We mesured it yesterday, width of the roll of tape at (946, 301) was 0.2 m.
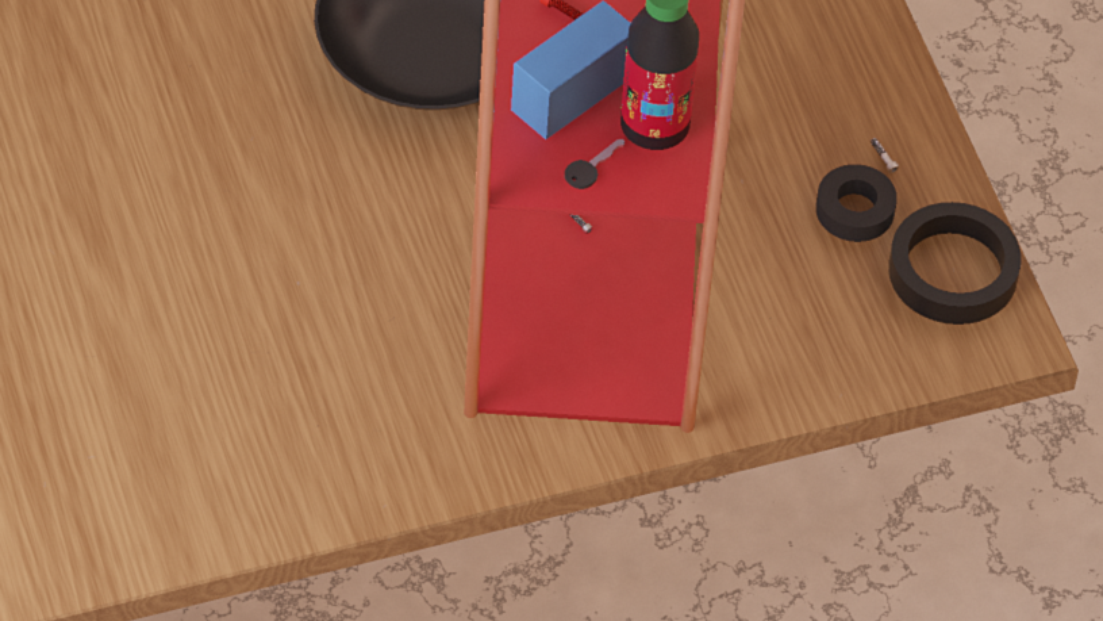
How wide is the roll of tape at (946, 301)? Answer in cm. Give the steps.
Physical size ≈ 20.0 cm, as given
Answer: 20.0 cm
